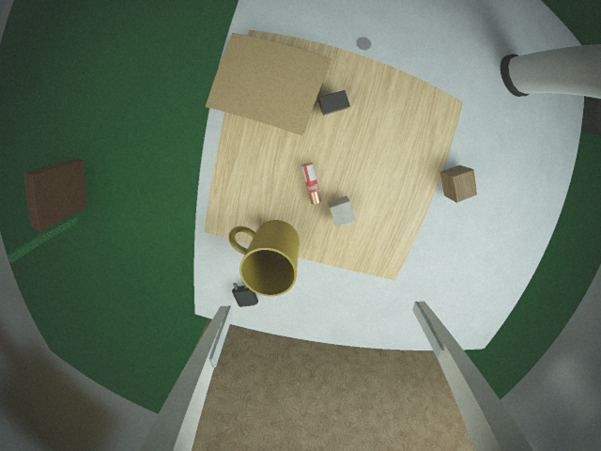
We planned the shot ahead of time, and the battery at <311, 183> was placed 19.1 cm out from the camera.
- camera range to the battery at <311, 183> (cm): 19.1
